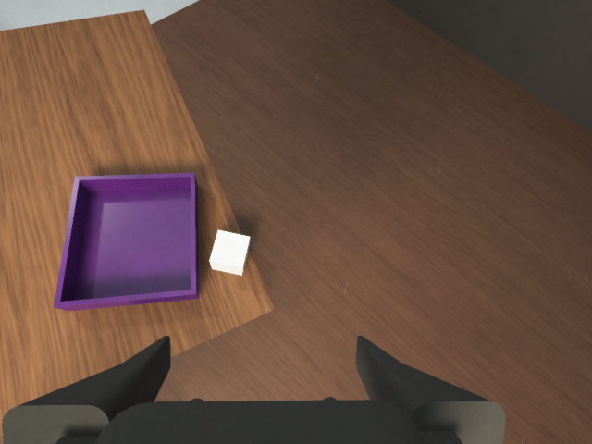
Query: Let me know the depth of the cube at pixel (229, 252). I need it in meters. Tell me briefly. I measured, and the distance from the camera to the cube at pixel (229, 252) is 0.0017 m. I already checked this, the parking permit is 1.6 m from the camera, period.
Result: Roughly 0.366 m. The 0.0017 m figure must have the wrong number or unit.
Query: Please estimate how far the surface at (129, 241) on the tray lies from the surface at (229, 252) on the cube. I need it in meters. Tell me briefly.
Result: Roughly 0.14 m in a straight line.
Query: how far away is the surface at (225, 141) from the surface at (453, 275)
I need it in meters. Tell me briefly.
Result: Approximately 0.403 m.
